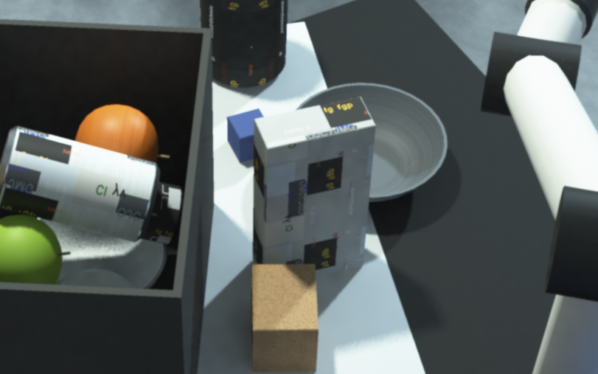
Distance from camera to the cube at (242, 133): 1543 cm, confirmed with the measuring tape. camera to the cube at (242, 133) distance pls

1543 cm can't be right. It looks like about 1543 mm.

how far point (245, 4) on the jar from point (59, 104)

They're about 228 mm apart.

